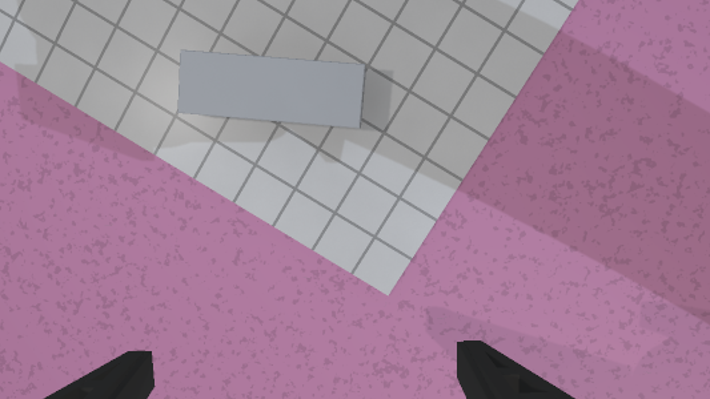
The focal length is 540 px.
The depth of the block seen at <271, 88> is 263 millimeters.
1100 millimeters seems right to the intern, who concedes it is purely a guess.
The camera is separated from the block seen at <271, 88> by 263 millimeters.
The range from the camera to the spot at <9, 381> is 321 millimeters.
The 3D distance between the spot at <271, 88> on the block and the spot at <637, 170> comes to 197 millimeters.
